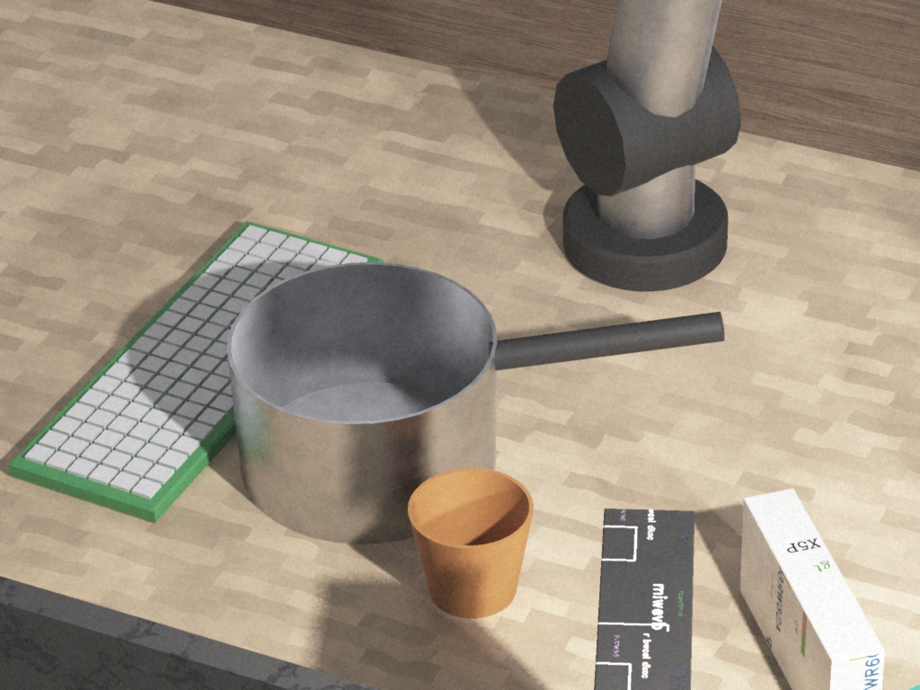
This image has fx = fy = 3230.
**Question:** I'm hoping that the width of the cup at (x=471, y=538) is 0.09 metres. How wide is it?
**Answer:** Width-wise, the cup at (x=471, y=538) comes in at 0.08 metres.

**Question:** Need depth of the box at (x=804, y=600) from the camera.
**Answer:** The range from the camera to the box at (x=804, y=600) is 2.19 metres.

